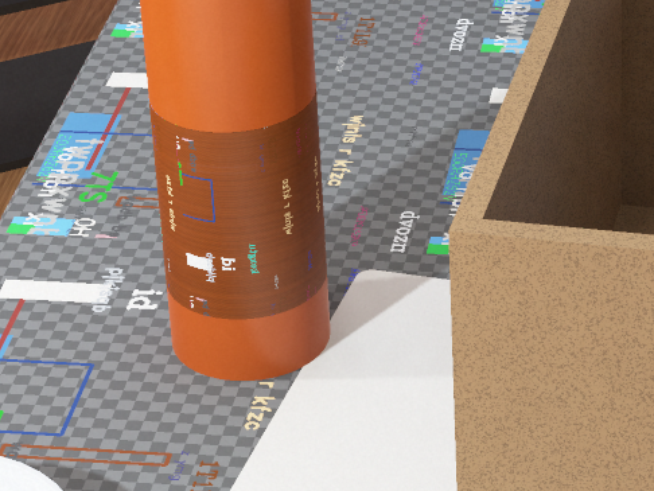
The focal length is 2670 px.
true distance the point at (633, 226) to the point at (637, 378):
0.398 metres
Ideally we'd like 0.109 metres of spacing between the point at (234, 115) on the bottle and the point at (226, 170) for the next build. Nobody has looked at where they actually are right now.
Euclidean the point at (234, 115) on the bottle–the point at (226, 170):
0.033 metres
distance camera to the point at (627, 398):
1.185 metres
